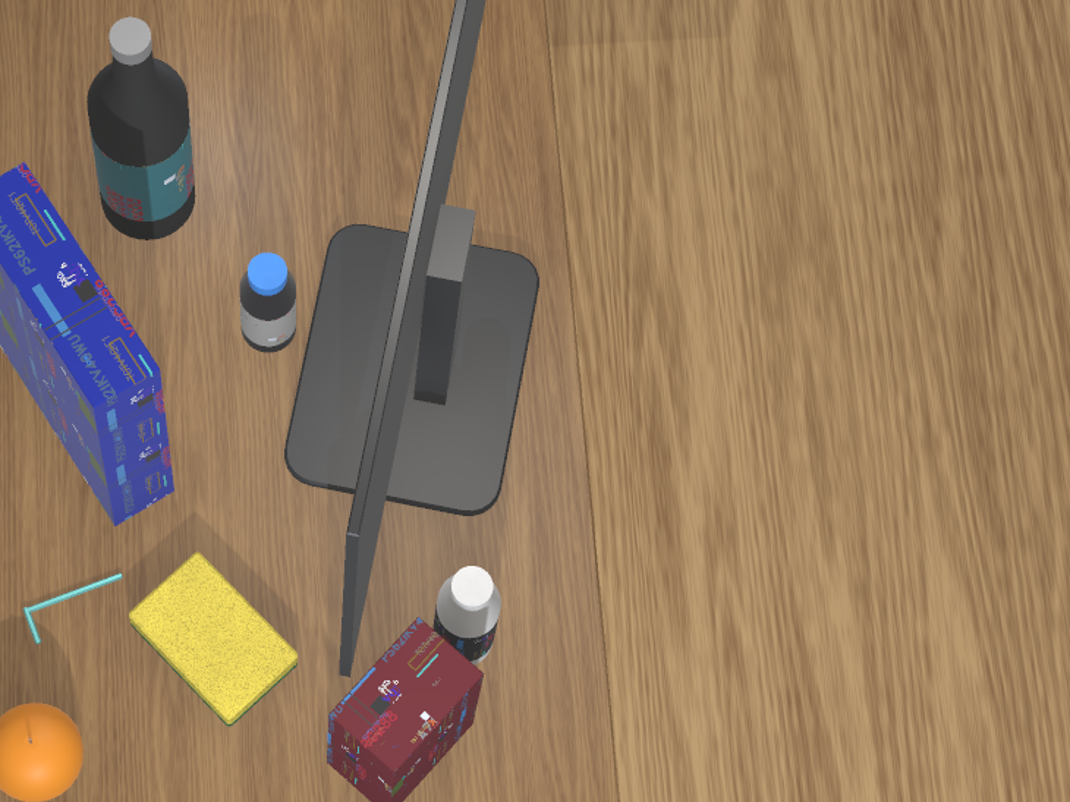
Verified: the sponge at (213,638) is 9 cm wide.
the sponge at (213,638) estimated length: 14 cm
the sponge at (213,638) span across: 9 cm
